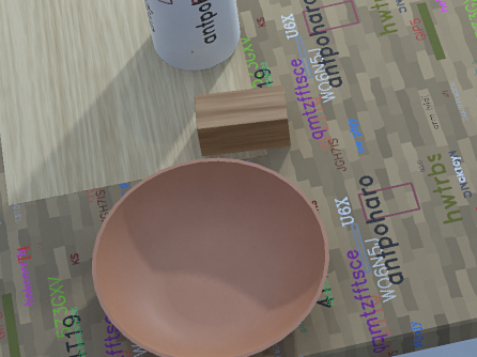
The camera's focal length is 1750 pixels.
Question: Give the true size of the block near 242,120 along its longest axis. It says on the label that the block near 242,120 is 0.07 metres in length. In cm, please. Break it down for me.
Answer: Real size ~ 7.0 cm (as stated)
No estimate is needed, so the answer is 7.0 cm.
